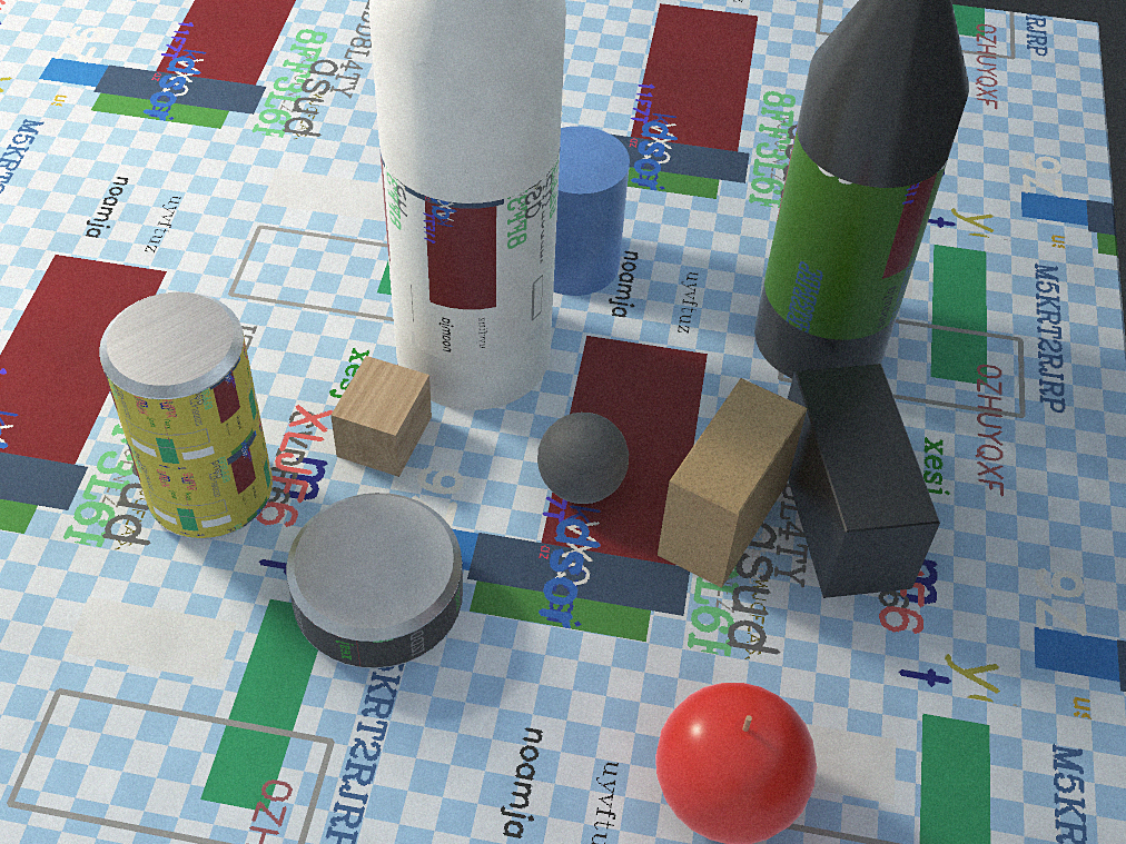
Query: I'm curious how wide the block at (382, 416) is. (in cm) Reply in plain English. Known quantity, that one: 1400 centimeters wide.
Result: Roughly 4.9 centimeters. The 1400 centimeters figure must have the wrong number or unit.
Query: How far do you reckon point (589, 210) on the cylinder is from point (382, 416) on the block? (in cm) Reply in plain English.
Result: It's about 16.7 centimeters.
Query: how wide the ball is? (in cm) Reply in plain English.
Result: It's about 4.6 centimeters across.
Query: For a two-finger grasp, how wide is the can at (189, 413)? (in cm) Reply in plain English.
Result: Around 6.4 centimeters, I'd say.
